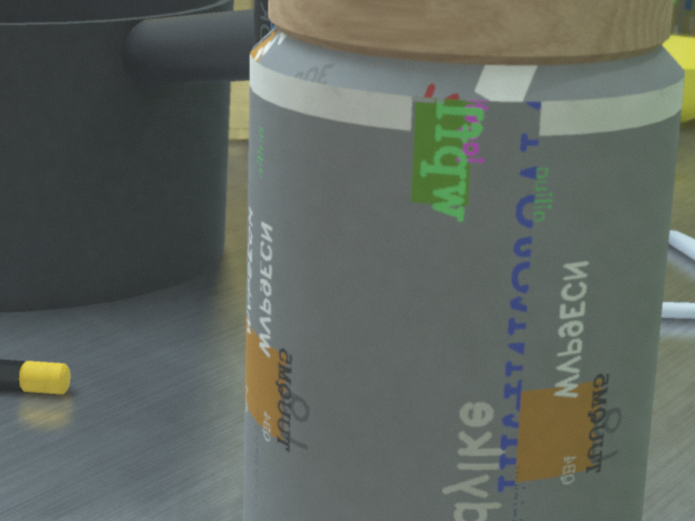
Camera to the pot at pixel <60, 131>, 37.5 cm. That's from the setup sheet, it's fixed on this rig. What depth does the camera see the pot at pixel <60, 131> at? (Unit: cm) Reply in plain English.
37.5 cm.
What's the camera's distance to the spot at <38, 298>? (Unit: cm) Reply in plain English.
The depth is 38.6 cm.
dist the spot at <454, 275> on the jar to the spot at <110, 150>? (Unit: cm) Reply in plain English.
Straight line: 19.6 cm.
